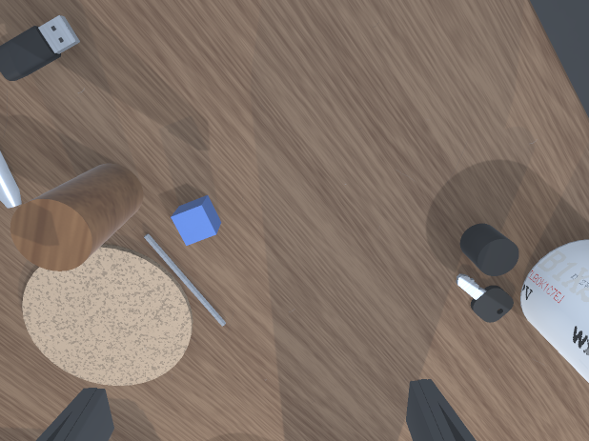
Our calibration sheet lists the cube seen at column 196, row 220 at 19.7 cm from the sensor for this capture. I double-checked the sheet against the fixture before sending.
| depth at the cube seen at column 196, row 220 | 19.7 cm |
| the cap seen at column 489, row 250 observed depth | 20.1 cm |
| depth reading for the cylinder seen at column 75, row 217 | 15 cm |
